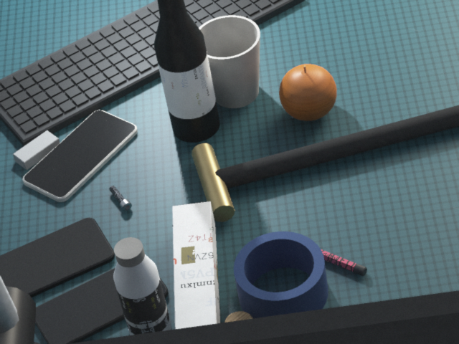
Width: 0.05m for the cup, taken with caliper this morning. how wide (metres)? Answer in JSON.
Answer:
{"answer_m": 0.05}
